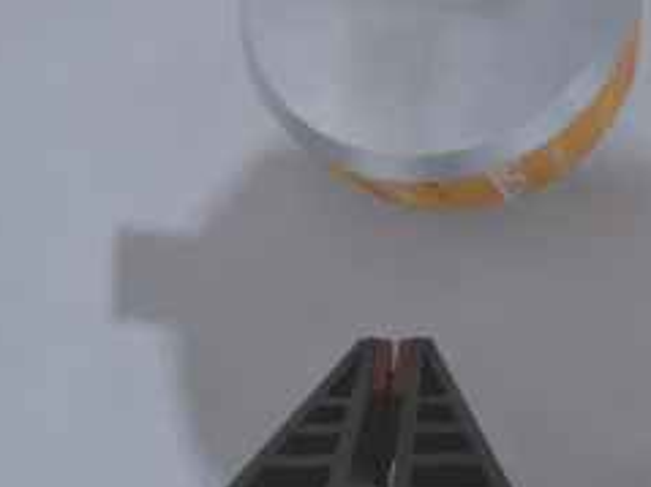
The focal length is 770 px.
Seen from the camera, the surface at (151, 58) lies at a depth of 21.4 cm.
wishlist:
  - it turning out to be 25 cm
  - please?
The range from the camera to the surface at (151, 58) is 21.4 cm.
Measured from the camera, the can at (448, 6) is 14.7 cm away.
